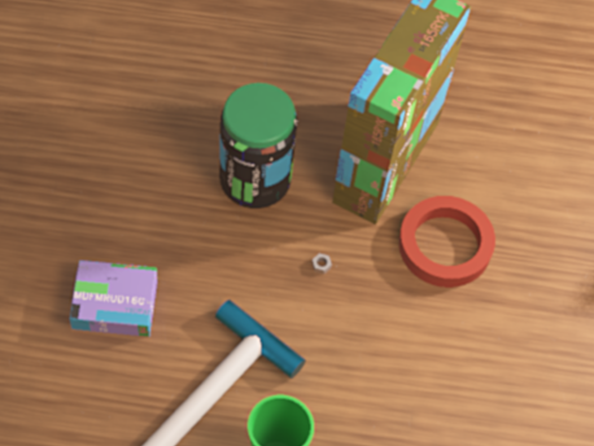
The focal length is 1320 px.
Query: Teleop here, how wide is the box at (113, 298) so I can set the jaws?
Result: 0.09 metres.
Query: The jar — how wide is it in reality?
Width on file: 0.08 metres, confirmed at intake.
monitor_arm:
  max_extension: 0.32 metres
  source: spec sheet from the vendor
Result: 0.08 metres.
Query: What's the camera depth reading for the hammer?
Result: 1.37 metres.
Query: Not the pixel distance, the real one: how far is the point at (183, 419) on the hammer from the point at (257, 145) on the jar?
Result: 0.3 metres.
